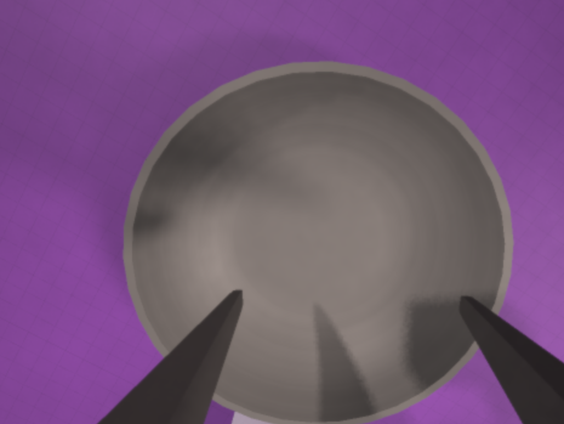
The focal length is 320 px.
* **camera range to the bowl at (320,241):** 14.1 cm.
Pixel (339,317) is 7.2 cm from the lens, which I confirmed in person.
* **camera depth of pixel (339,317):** 7.2 cm.
